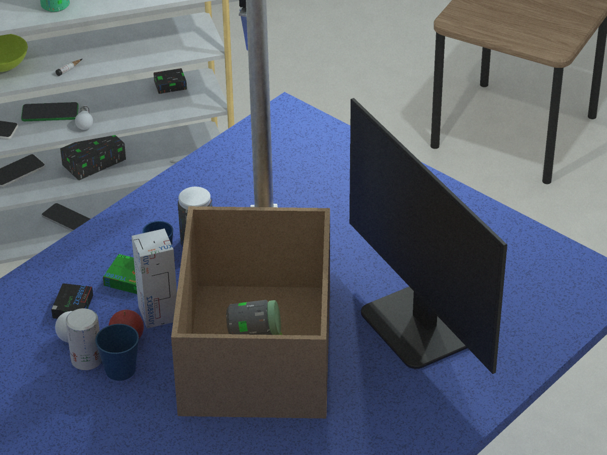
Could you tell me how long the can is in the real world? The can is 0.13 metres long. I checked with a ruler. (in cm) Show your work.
Real size ≈ 13.0 cm (given)
No estimate is needed, so the answer is 13.0 cm.
